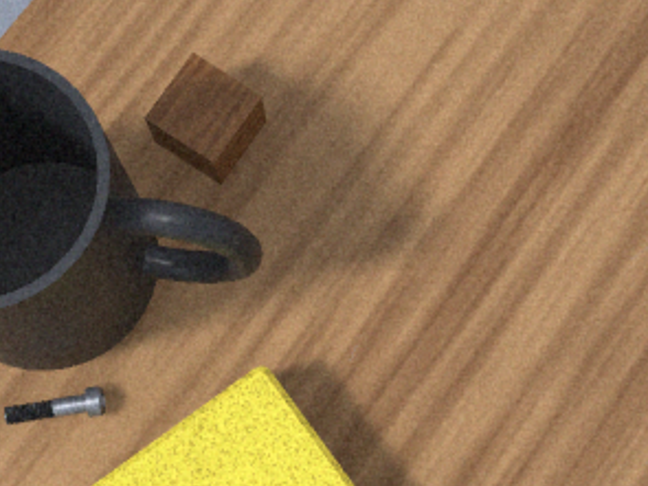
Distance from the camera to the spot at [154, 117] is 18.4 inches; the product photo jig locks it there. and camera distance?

18.4 inches

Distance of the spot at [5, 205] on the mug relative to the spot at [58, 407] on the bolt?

2.7 inches

